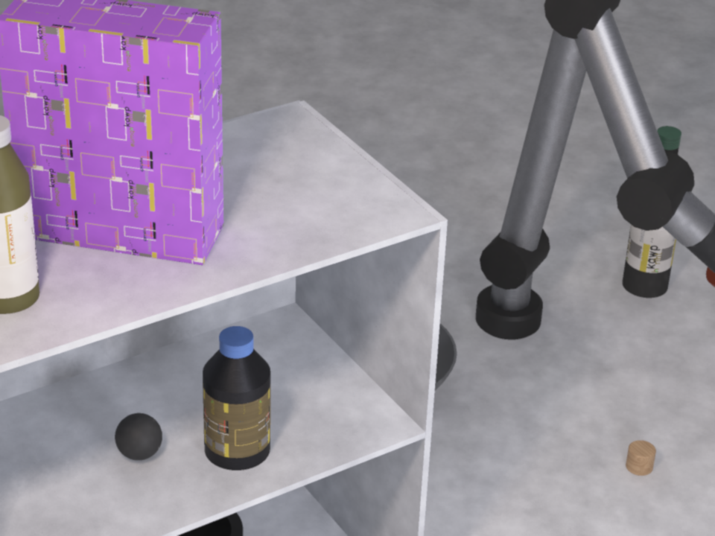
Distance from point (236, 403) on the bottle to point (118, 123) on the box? 0.29 m.
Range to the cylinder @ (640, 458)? 1.87 m.
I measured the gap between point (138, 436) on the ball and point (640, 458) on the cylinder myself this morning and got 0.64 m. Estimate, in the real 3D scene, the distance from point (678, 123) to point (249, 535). 1.11 m.
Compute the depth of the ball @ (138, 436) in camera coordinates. 1.49 m.
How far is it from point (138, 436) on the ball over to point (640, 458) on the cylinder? 0.64 m.
